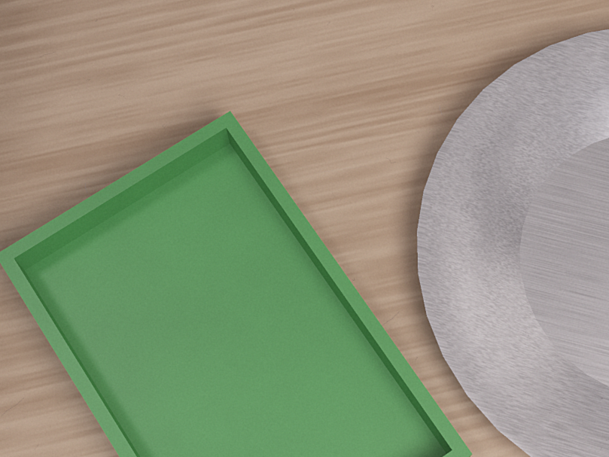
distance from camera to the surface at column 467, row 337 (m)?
0.49 m

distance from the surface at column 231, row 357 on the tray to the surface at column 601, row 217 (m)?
0.17 m

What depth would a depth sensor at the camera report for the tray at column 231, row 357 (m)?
0.503 m

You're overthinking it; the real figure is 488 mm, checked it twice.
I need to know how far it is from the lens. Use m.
0.488 m

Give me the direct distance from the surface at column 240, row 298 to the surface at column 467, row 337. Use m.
0.095 m

